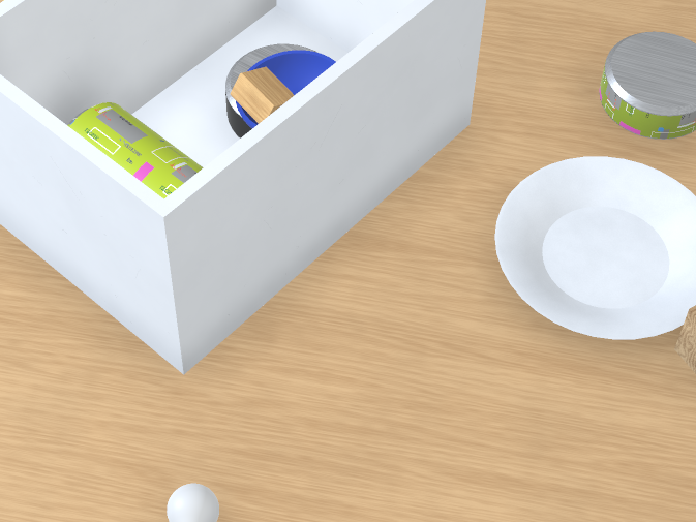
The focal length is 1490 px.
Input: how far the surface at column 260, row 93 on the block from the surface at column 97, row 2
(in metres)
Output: About 0.13 meters, straight-line.
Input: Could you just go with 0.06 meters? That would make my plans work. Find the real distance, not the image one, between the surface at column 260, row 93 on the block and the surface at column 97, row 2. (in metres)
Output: About 0.13 meters apart.
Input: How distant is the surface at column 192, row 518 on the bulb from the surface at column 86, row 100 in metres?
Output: Estimated: 0.33 meters.
